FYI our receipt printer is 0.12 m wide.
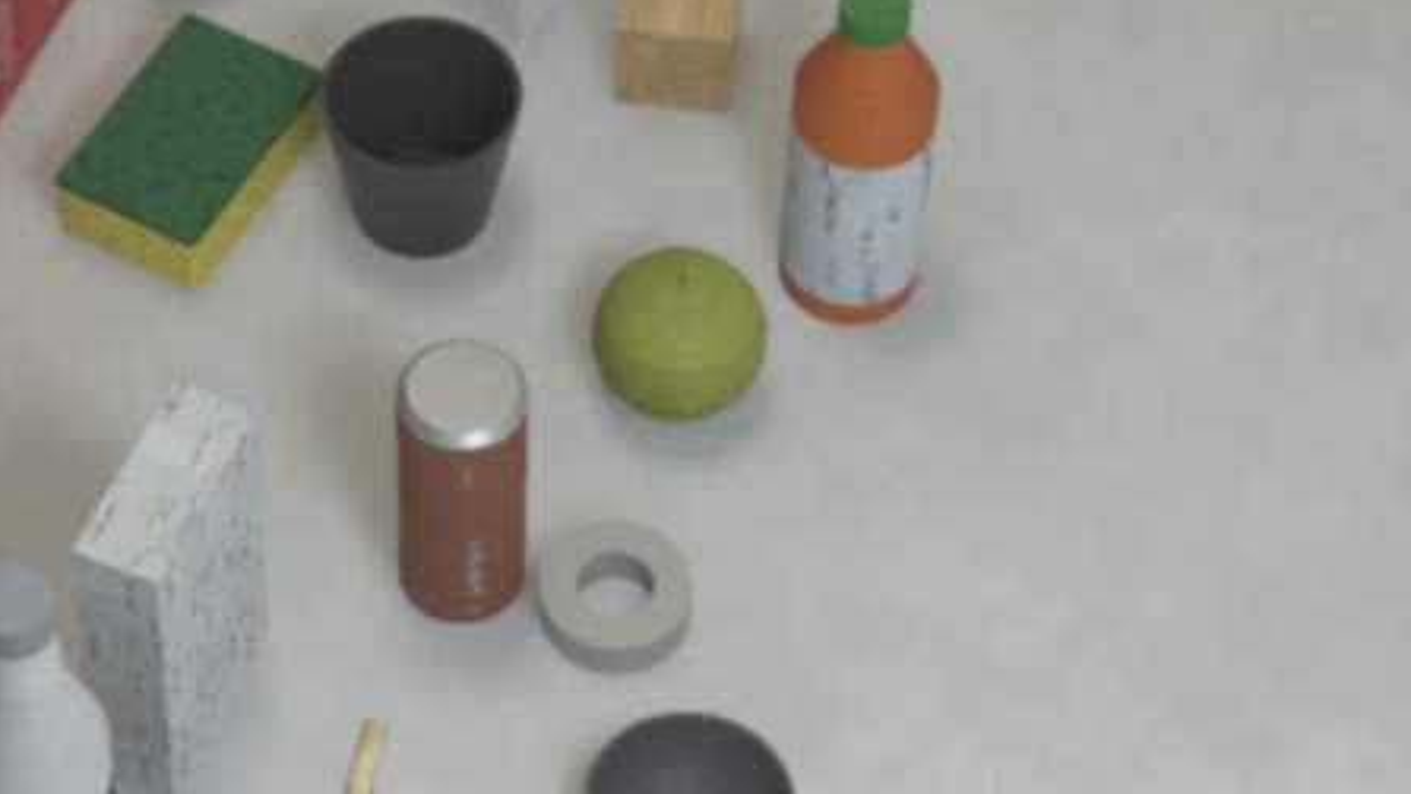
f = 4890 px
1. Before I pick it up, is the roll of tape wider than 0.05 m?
Yes.
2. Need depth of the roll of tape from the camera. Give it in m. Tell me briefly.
The depth of the roll of tape is 2.03 m.
